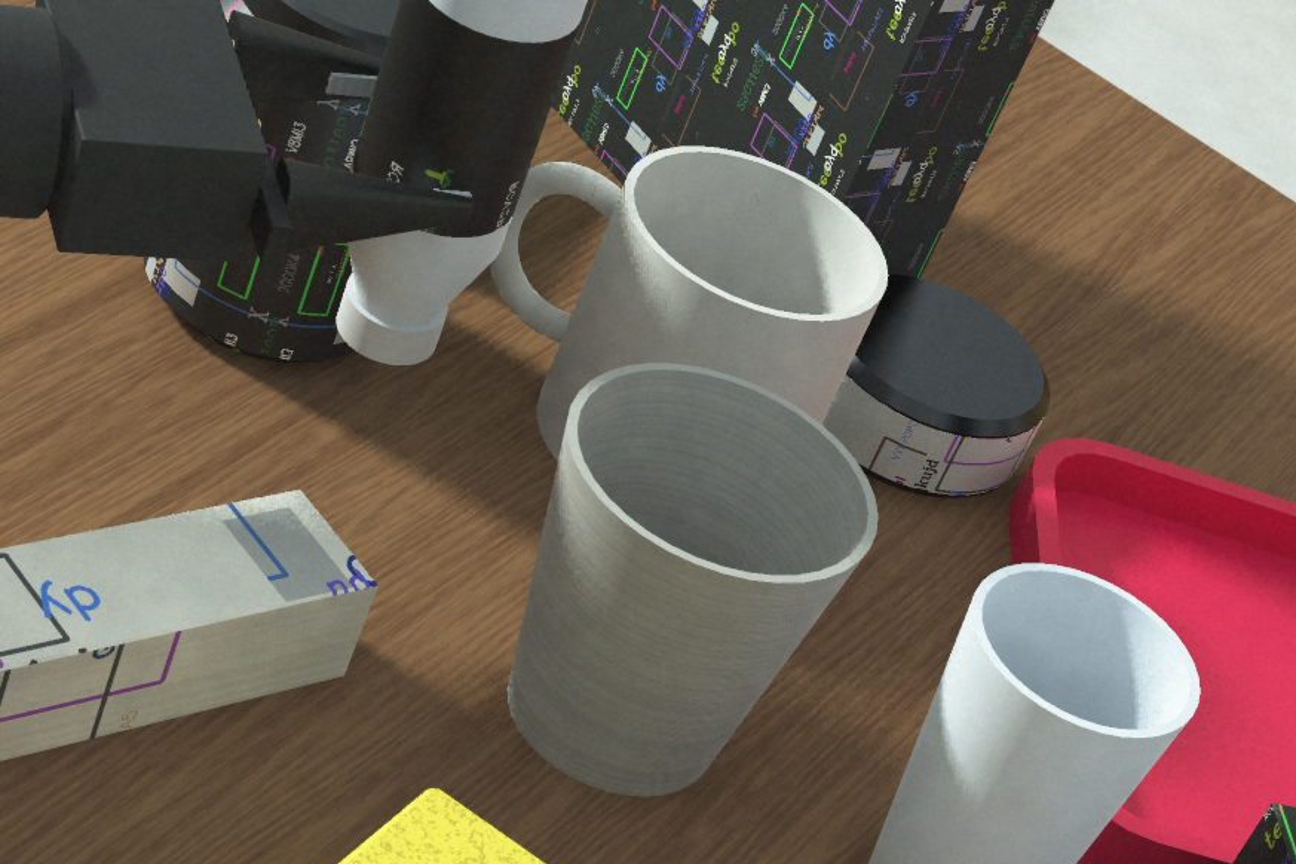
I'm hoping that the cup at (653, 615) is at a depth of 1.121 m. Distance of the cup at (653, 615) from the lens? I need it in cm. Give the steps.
Real size ~ 8.0 cm
Endpoints: (537, 553), (818, 615)
Apparent size = sqrt((818 - 537)**2 + (615 - 553)**2) = 288 px
Focal length ~ 3150 px
Depth = focal length * real size / apparent size = 3150 * 8.0 / 288 = 87.5 cm
